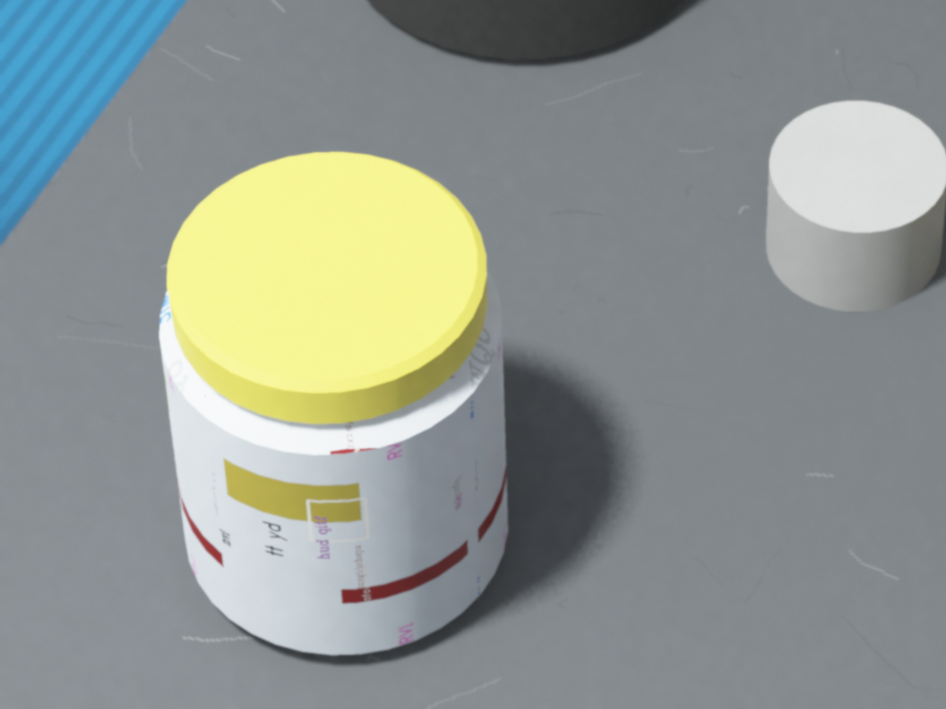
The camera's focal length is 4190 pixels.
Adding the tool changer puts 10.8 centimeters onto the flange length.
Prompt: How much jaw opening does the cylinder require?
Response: about 4.5 centimeters

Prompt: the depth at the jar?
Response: about 93.1 centimeters

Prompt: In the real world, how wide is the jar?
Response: about 7.7 centimeters

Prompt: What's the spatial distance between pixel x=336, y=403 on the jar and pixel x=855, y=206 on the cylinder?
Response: about 18.3 centimeters

